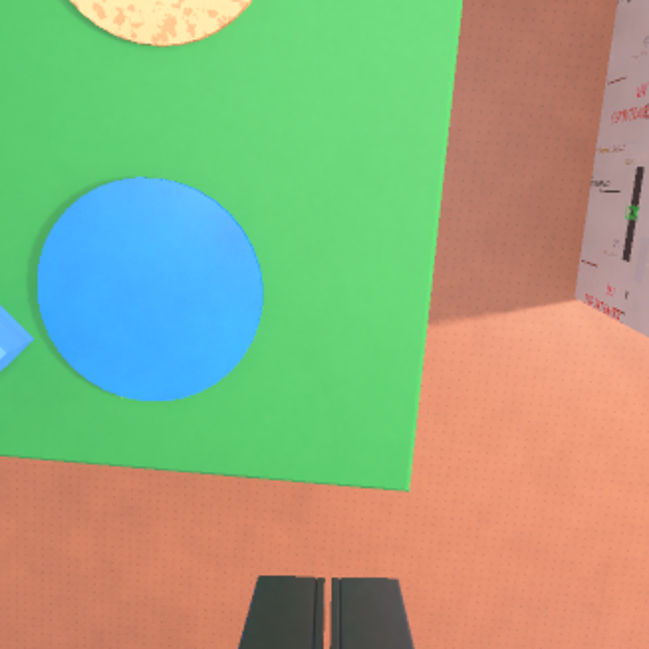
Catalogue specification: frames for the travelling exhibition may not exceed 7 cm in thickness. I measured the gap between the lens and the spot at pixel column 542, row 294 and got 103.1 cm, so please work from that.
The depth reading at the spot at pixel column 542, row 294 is 103.1 cm.
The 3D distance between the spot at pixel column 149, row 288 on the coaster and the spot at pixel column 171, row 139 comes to 6.1 cm.
